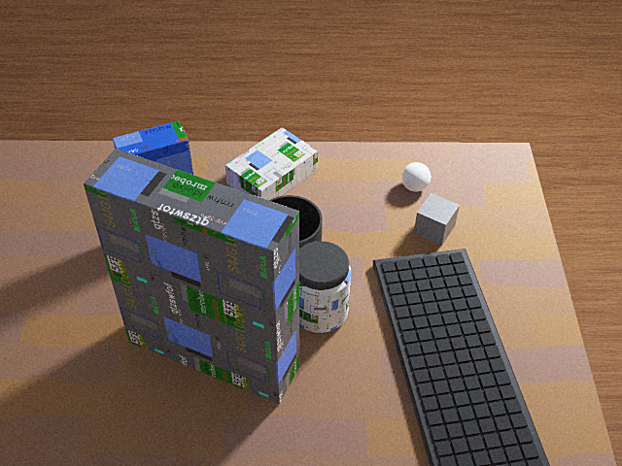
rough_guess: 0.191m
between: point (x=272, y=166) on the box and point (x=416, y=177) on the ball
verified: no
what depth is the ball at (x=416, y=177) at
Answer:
1.157m
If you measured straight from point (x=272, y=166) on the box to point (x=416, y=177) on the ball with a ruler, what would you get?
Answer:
0.209m
